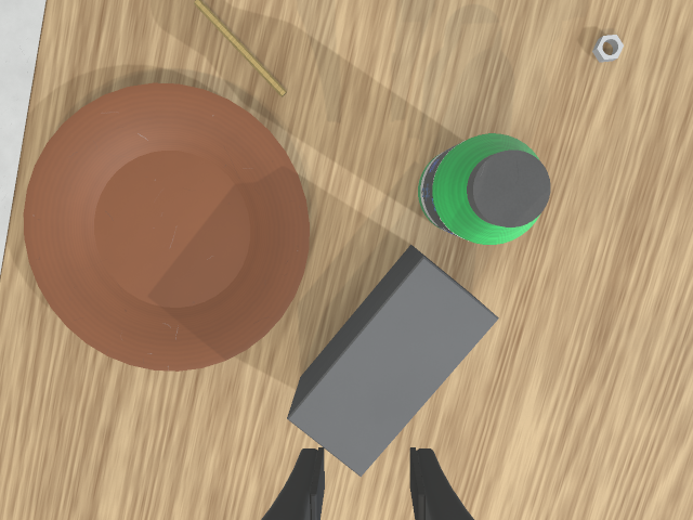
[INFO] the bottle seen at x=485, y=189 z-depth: 21.8 cm
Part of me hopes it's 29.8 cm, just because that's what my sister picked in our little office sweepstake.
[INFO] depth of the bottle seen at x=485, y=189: 21.8 cm
